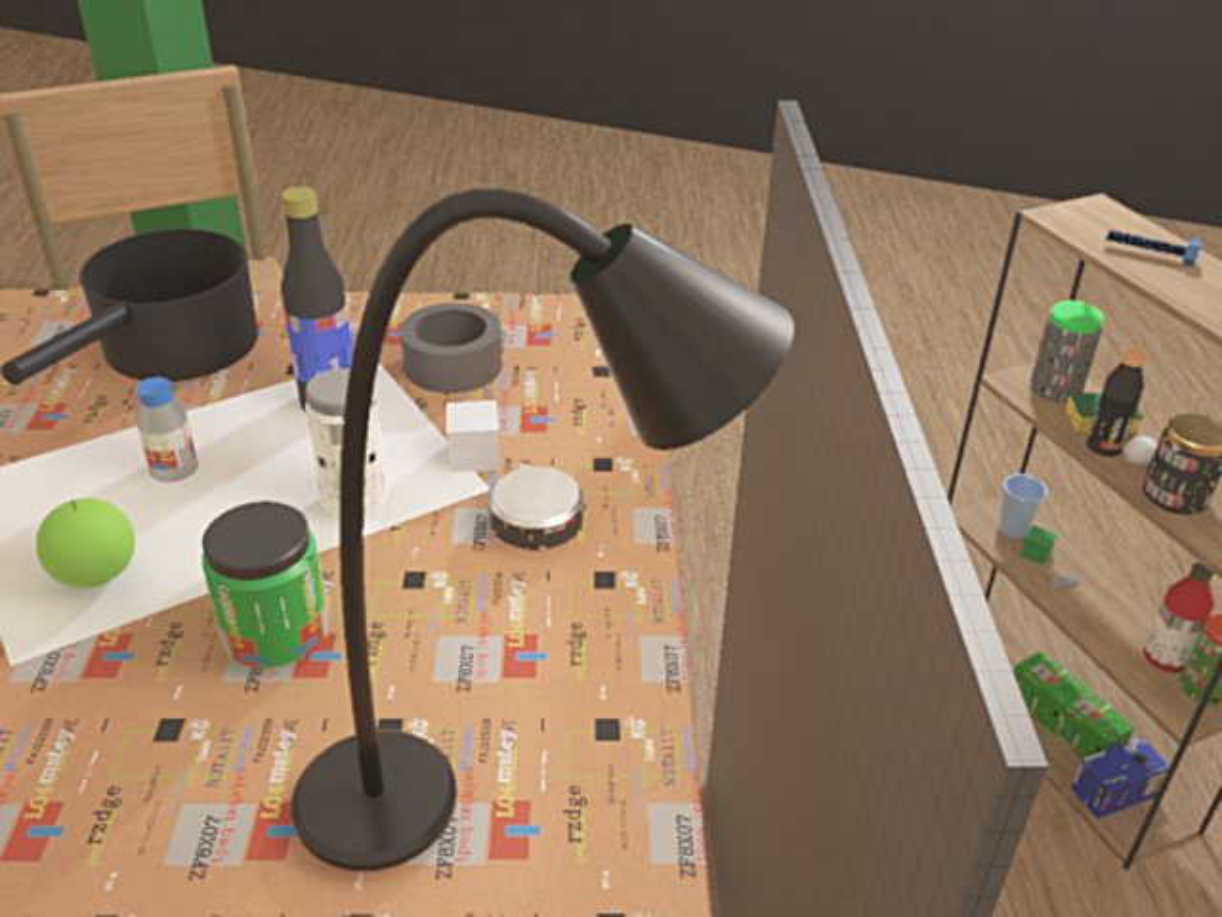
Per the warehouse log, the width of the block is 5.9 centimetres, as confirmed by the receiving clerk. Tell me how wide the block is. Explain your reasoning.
Actual span ≈ 5.9 cm (from the question)
So the width is 5.9 cm.
